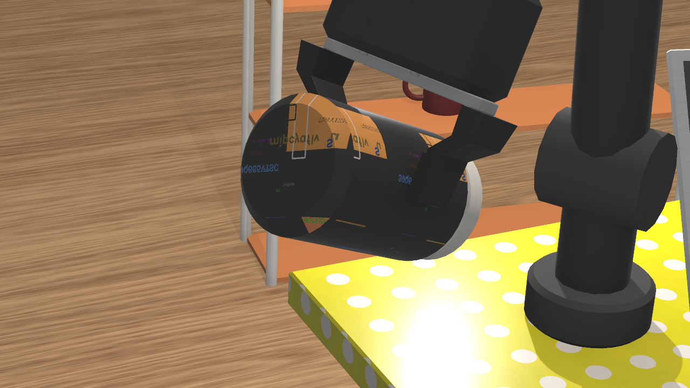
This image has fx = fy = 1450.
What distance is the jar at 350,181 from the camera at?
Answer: Approximately 652 mm.
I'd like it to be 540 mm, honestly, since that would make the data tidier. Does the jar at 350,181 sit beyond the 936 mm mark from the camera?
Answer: No
